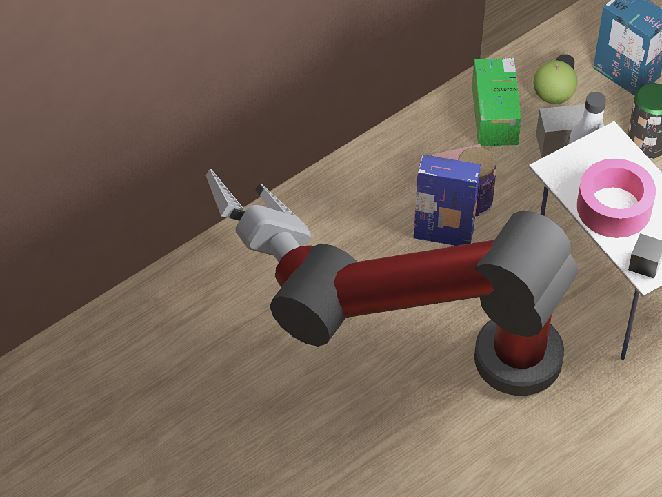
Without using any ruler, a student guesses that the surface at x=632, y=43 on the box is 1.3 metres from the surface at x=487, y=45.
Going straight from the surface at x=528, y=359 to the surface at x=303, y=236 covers 0.39 metres.
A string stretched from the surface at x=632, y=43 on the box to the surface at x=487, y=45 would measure 1.03 metres.
